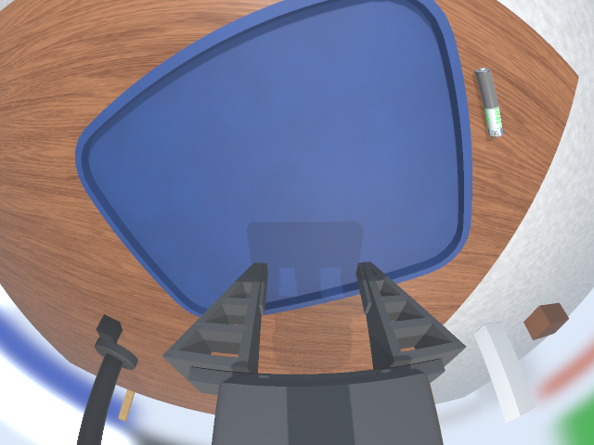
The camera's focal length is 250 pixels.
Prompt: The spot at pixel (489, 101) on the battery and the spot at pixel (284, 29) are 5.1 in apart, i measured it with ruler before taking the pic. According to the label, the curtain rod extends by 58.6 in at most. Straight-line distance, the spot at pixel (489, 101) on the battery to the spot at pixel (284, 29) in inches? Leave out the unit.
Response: 5.1

